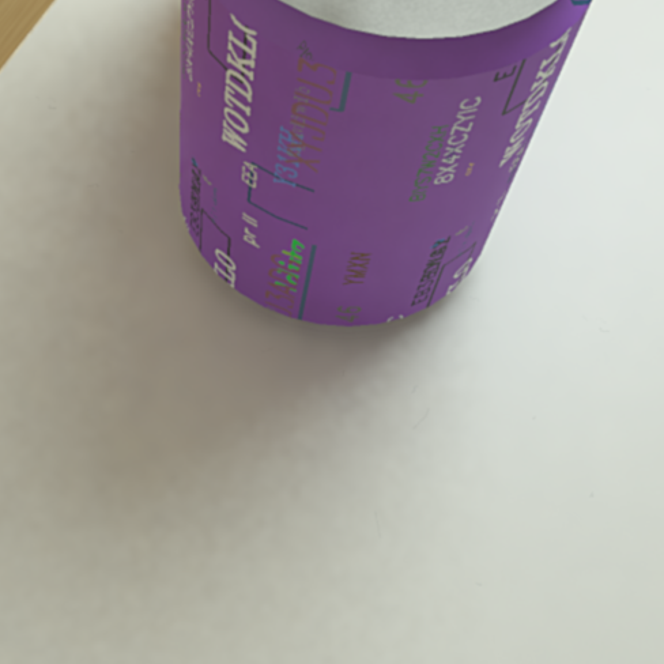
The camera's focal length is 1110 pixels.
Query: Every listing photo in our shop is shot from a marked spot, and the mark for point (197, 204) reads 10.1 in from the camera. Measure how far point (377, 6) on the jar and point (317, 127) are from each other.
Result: About 1.2 in.
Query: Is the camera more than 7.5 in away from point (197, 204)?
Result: Yes.
